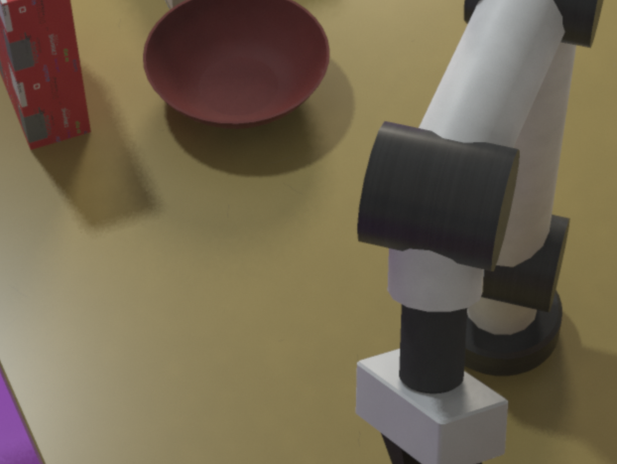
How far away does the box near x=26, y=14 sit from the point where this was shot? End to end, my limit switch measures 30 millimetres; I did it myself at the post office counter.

1627 millimetres

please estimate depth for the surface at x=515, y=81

1199 millimetres

